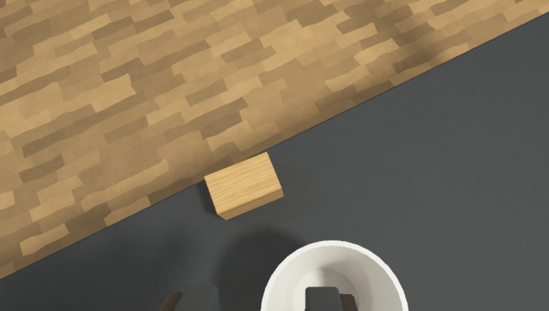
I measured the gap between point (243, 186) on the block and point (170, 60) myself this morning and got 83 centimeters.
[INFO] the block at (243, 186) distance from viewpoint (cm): 28
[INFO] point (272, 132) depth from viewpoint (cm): 94
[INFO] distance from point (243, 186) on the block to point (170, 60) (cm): 83
